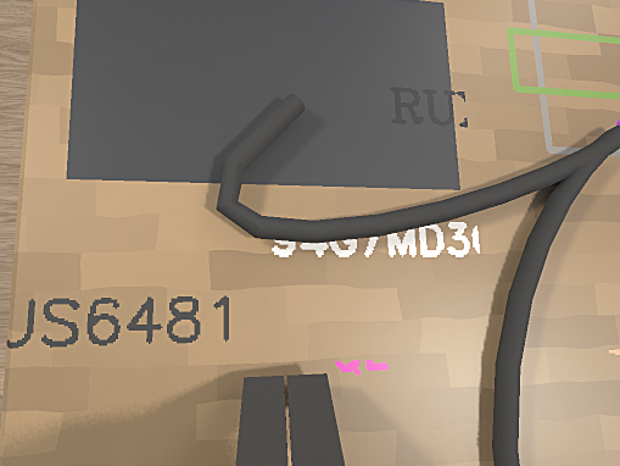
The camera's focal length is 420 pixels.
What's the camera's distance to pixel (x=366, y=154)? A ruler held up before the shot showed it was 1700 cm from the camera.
It looks closer to 13.5 cm, so I'd double-check that 1700 cm.
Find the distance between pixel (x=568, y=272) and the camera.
about 14.5 cm
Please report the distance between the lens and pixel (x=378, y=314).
about 12.6 cm
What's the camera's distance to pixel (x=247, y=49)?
about 13.2 cm
